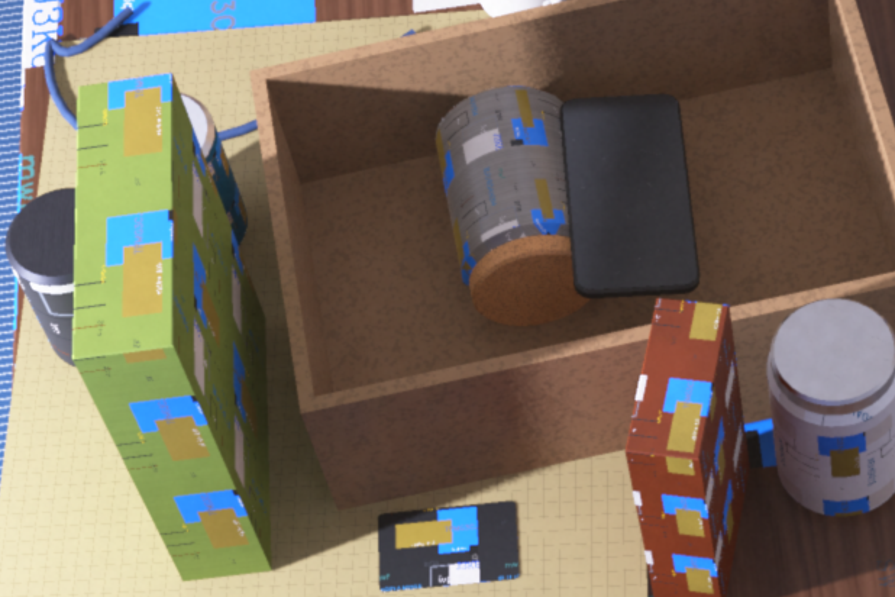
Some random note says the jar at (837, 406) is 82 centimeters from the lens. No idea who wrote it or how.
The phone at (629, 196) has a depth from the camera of 176 centimeters.
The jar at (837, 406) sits 160 centimeters from the camera.
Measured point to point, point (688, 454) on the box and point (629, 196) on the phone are 27 centimeters apart.
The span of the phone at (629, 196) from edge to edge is 8 centimeters.
